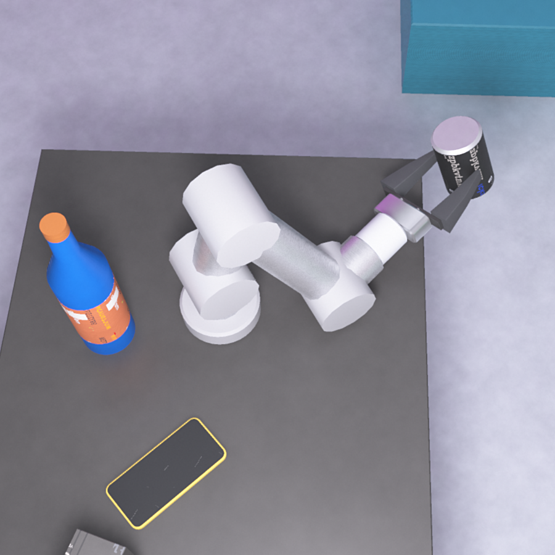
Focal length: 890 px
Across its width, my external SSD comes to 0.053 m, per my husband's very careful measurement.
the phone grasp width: 0.072 m.
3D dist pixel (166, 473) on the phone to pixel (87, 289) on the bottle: 0.27 m.
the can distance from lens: 1.238 m.
